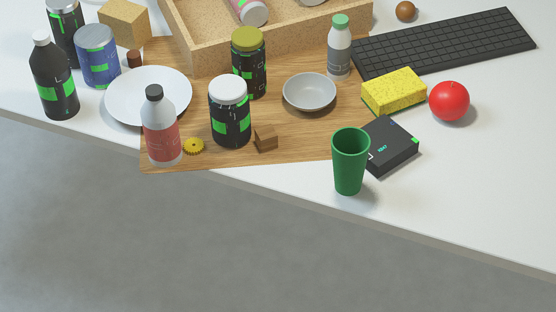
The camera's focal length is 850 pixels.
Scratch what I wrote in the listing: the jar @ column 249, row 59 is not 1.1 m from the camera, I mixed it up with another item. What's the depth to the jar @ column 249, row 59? About 1.5 m
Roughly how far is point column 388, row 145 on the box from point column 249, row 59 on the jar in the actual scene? About 0.3 m
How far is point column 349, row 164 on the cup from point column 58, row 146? About 1.6 m
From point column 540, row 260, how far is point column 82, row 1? About 1.1 m
